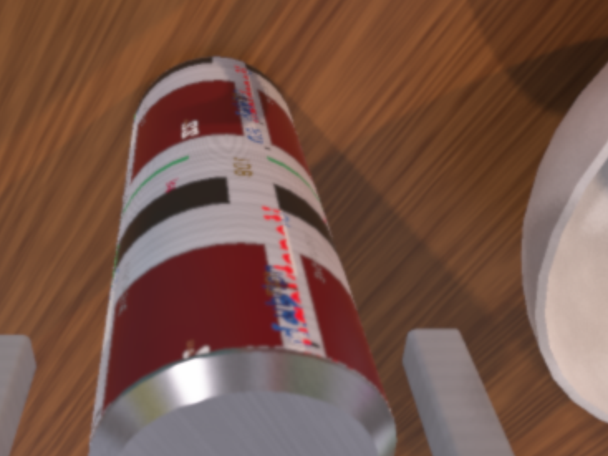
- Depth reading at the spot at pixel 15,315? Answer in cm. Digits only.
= 25.2
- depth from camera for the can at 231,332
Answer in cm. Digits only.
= 10.1
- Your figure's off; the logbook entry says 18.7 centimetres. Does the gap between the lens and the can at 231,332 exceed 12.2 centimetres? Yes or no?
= yes
